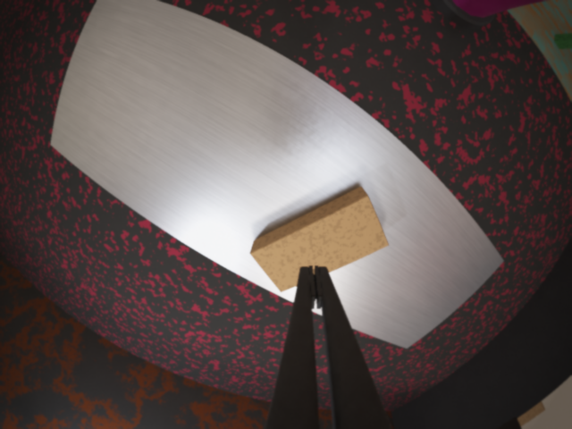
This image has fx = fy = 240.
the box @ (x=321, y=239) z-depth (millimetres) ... 227
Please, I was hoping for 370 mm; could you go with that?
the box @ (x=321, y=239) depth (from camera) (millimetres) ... 227
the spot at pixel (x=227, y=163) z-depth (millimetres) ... 226
